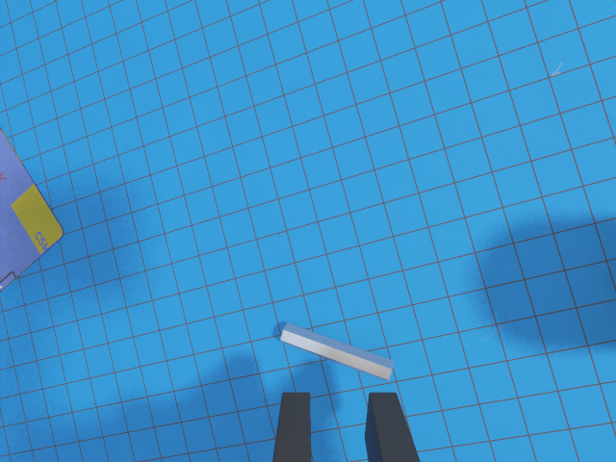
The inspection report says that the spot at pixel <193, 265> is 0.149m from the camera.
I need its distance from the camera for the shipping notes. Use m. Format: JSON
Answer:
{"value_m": 0.149}
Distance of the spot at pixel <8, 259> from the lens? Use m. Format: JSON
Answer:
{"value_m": 0.167}
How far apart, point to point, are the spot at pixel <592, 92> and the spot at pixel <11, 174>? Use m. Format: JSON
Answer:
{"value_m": 0.215}
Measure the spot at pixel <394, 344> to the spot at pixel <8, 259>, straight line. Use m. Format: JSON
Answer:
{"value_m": 0.159}
